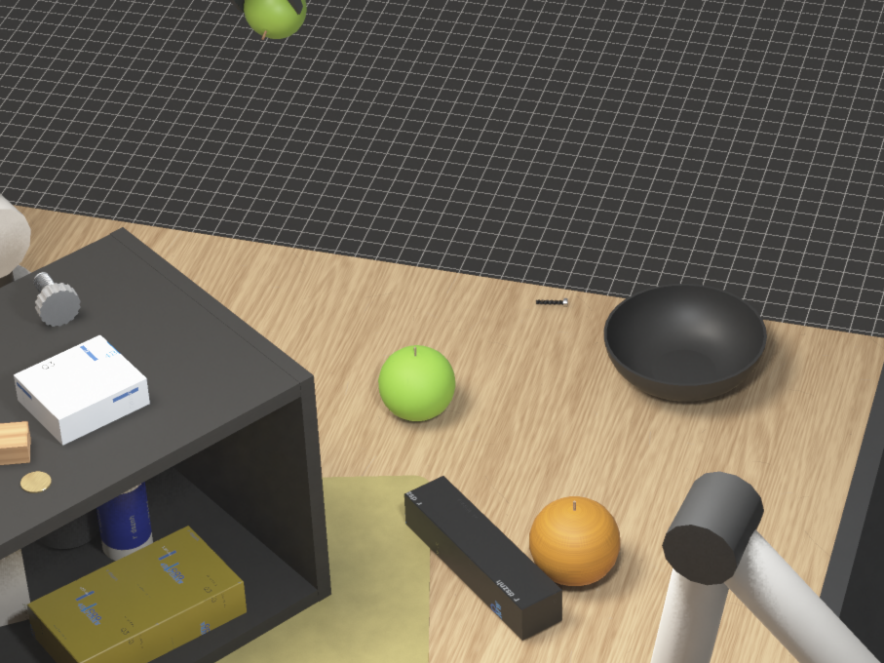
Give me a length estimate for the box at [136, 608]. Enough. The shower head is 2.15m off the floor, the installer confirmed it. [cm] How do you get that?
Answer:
Distance from the camera ≈ 254.3 cm
Opposite edges: (49, 652), (224, 563)
Size in the image = √((224 - 49)² + (652 - 563)²) = 196 px
Focal length ≈ 2830 px
True size = distance from the camera · size in the image / focal length = 254.3 · 196 / 2830 = 17.6 cm
